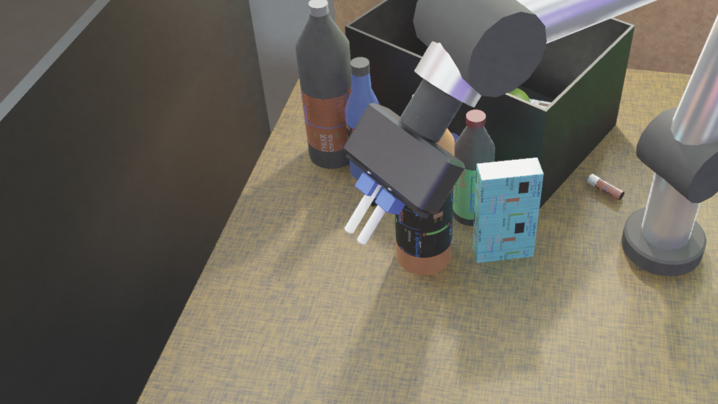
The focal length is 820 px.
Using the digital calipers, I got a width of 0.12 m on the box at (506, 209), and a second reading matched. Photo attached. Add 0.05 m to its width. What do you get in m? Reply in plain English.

That would be 0.17 m.

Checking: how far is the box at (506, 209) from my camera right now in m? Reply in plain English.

That's 1.47 m.

